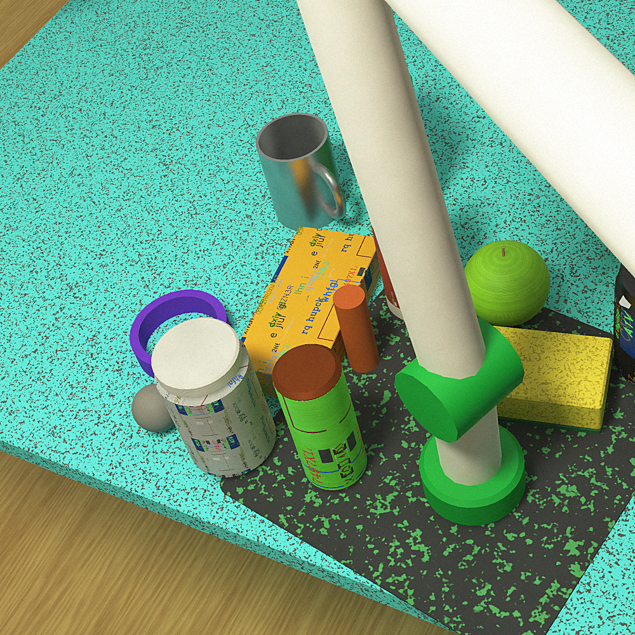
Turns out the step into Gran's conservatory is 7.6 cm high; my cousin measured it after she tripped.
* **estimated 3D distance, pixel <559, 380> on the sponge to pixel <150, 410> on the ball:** 34.5 cm
